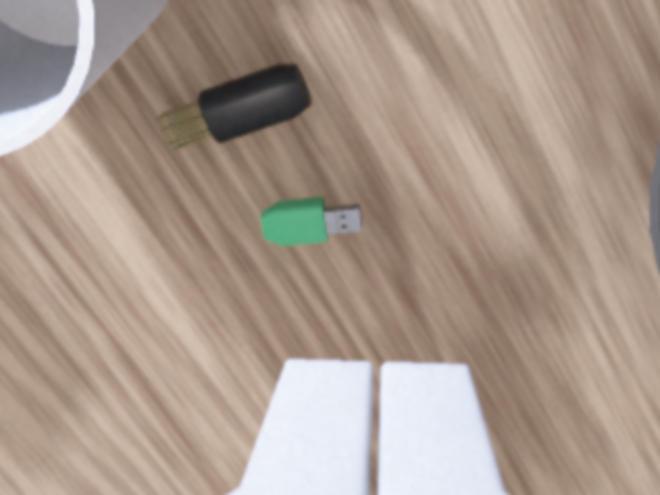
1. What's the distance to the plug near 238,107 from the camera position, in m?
0.3 meters
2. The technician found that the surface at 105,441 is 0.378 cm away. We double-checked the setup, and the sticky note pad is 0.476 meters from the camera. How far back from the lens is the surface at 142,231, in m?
0.337 meters
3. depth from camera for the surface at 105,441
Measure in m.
About 0.378 meters, going by the photo. Is 0.378 cm a typo?
